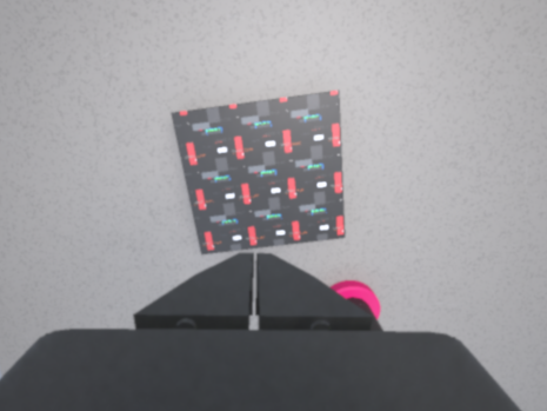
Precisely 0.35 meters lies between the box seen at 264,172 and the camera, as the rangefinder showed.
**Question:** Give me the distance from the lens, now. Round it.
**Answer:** The distance between the lens and the box seen at 264,172 is 0.35 meters.

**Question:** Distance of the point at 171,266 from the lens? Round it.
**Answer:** Seen from the camera, the point at 171,266 lies at a depth of 0.41 meters.

